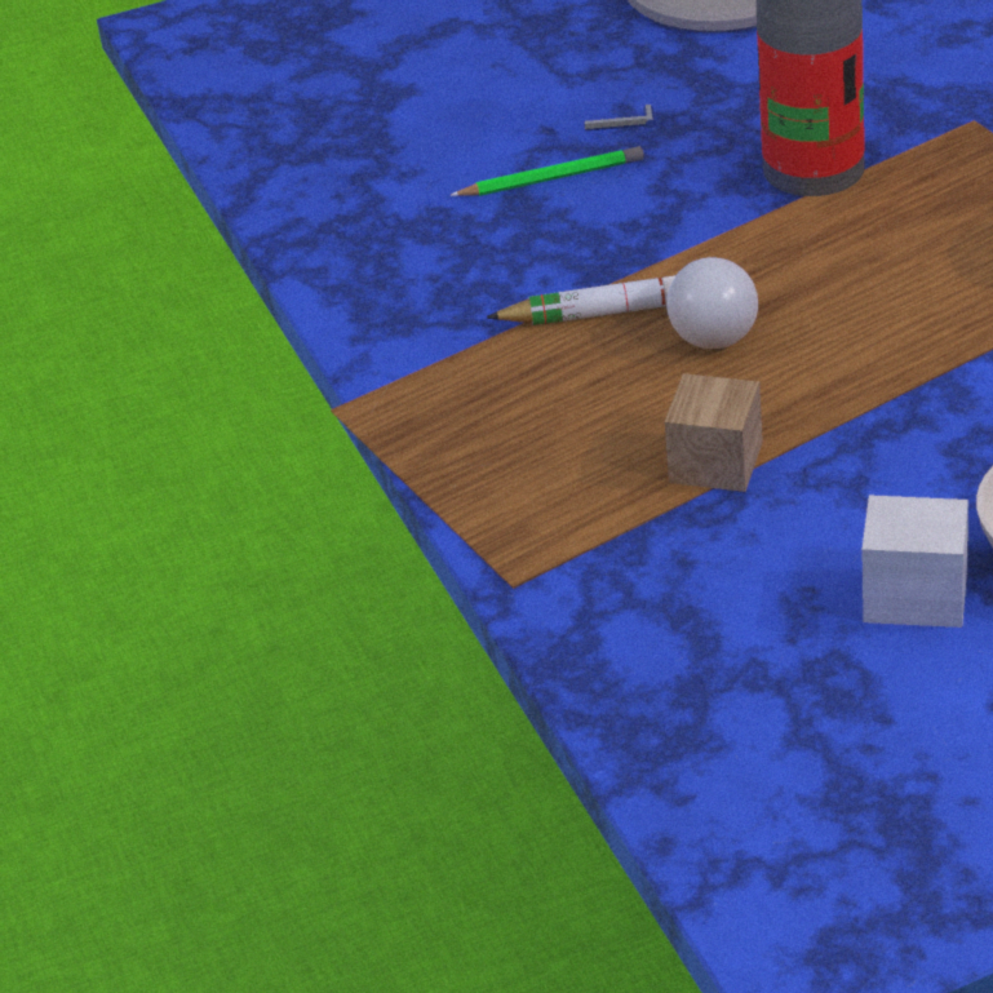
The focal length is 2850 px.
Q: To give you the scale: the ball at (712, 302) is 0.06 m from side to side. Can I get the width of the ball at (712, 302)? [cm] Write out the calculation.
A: Real size ≈ 6.0 cm (your figure)
So the width is 6.0 cm.
